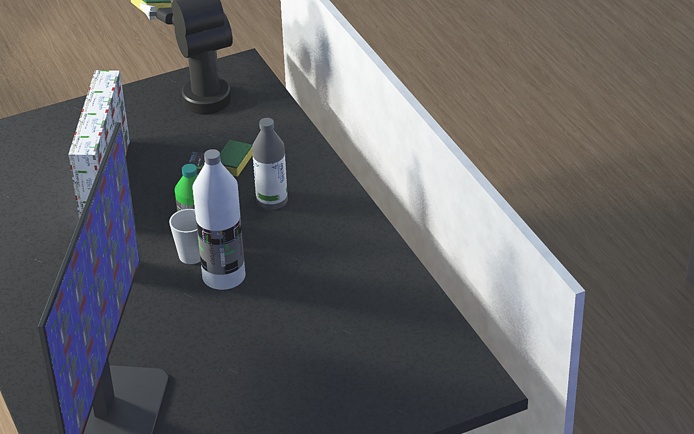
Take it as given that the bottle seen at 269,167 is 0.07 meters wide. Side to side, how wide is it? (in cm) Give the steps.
Actual size: about 7.0 cm (given)
Answer: 7.0 cm
